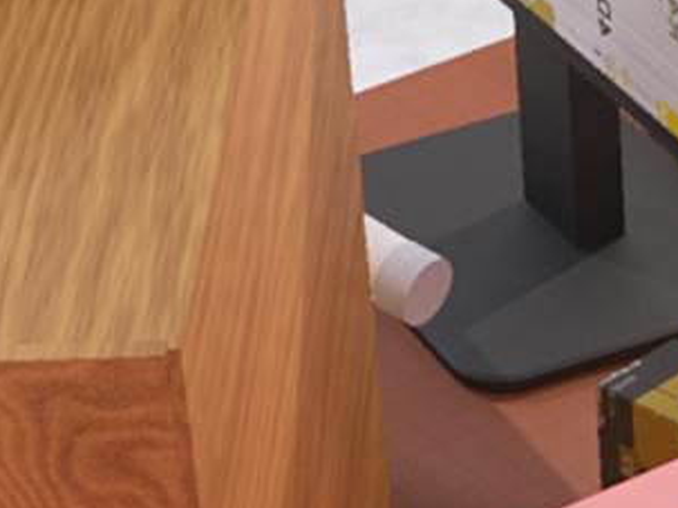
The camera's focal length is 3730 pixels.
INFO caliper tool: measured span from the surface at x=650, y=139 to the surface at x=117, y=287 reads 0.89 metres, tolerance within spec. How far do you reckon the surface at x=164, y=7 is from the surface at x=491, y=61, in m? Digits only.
0.85

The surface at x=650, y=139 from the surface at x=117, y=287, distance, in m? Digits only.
0.89

